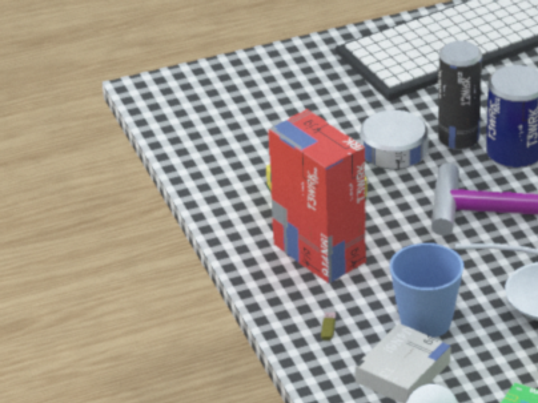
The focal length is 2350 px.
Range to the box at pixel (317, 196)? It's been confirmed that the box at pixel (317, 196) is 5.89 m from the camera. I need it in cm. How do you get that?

Depth ≈ 589.0 cm, as given
There's nothing to calculate: the depth is 589.0 cm.
